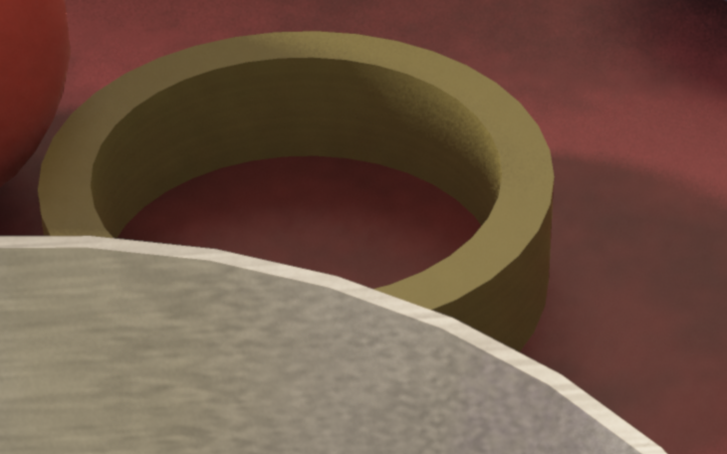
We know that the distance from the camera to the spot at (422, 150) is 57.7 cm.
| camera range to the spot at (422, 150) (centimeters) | 57.7 |
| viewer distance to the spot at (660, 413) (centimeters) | 51 |
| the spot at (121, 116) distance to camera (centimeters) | 55.3 |
